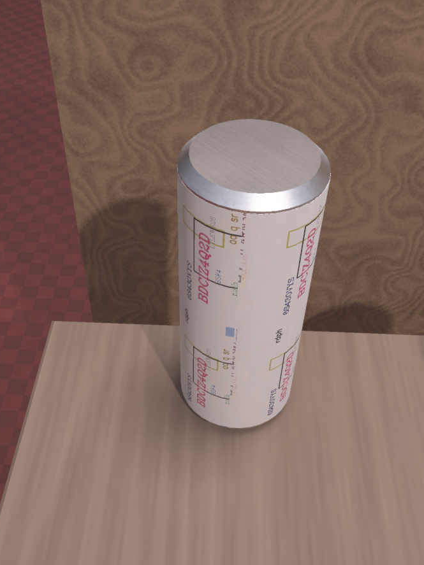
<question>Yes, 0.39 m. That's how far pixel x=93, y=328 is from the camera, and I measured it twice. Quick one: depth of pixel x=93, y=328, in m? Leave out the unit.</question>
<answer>0.39</answer>
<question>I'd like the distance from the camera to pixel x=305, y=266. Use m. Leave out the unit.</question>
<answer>0.267</answer>
